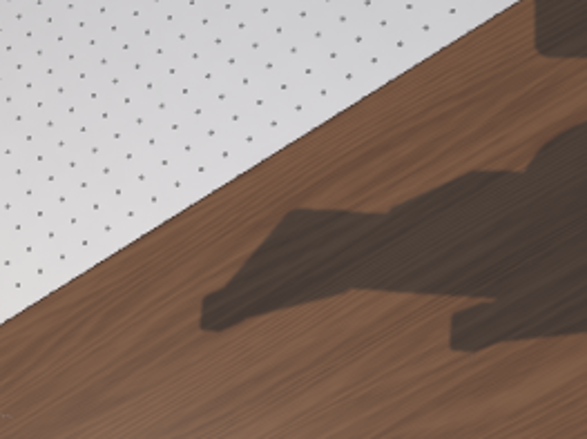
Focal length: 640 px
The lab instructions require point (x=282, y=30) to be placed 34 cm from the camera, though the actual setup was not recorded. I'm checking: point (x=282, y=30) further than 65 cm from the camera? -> Yep
